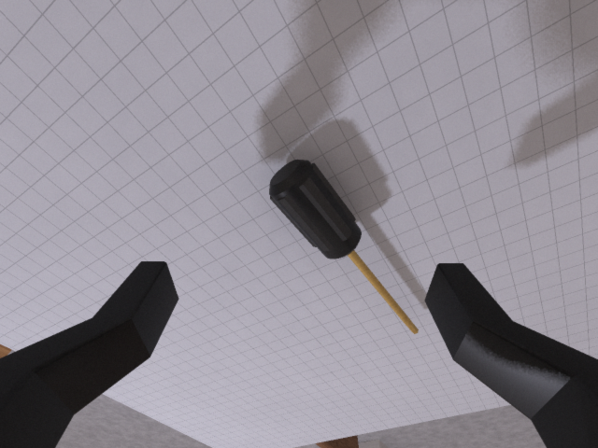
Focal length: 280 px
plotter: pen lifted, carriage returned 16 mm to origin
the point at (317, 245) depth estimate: 125 mm
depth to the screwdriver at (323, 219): 114 mm
